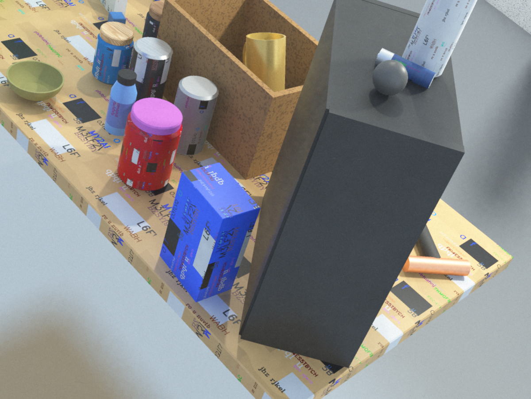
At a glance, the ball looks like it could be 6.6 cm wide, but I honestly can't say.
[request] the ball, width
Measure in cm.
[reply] 3.9
